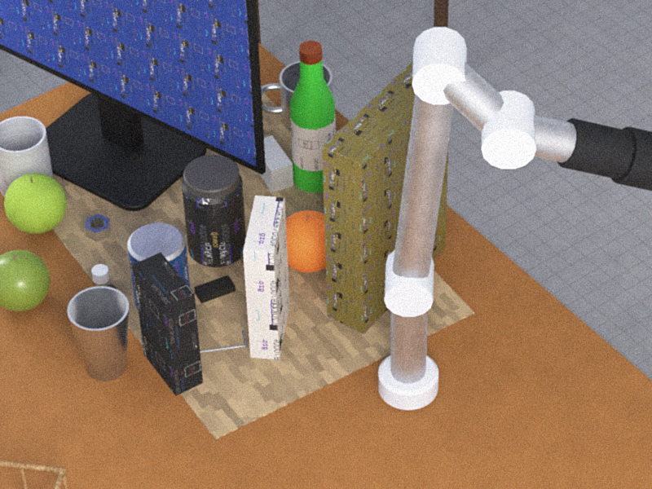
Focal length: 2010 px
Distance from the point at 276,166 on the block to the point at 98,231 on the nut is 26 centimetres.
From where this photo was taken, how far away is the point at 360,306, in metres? That's 2.55 m.
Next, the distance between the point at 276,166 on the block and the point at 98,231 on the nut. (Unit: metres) From what you told me, 0.26 m.
